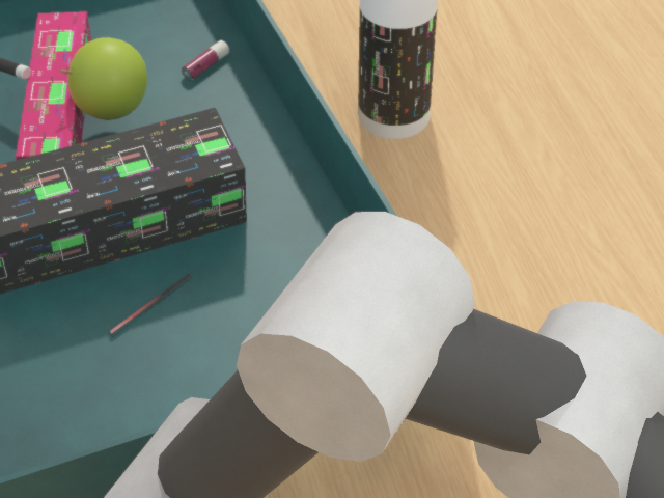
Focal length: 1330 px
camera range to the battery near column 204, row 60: 1212 millimetres.
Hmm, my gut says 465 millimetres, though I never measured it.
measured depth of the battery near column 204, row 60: 1212 millimetres.
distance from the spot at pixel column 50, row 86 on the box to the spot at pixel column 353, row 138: 265 millimetres.
